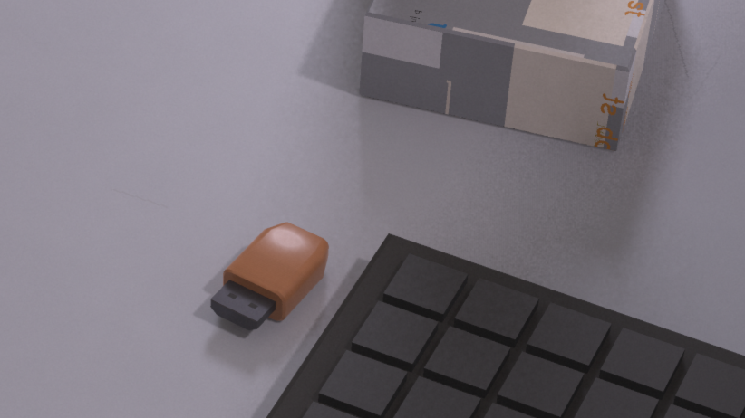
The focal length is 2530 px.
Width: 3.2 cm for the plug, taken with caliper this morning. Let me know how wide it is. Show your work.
True size = 3.2 cm (from the question)
So the width is 3.2 cm.
